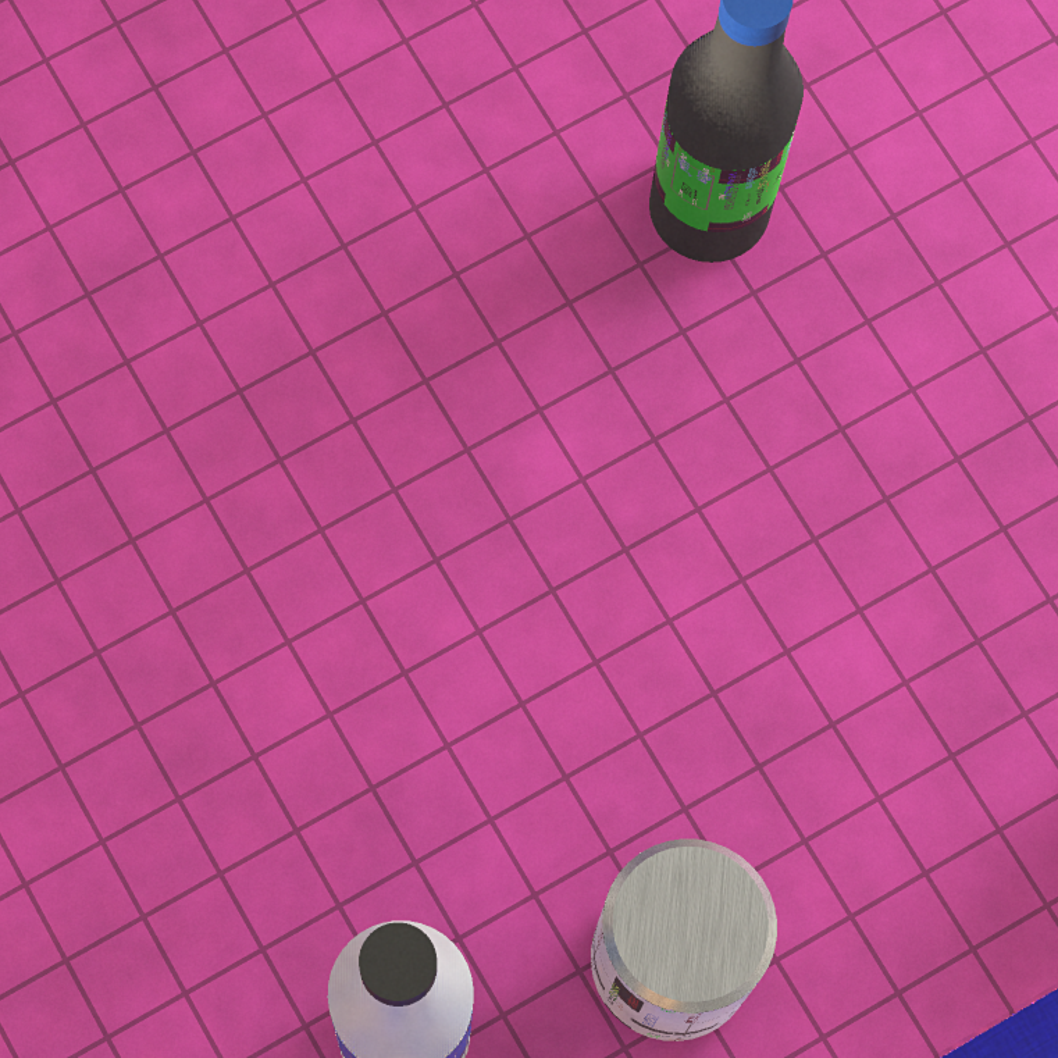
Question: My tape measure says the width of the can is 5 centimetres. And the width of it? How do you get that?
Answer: True span = 5.0 cm (as stated)
There's nothing to calculate: the width is 5.0 cm.
